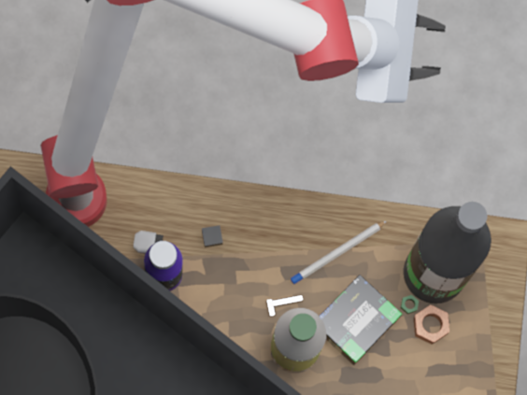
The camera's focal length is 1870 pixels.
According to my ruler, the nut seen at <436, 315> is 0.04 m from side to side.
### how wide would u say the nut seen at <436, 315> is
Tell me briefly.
The width of the nut seen at <436, 315> is 0.04 m.

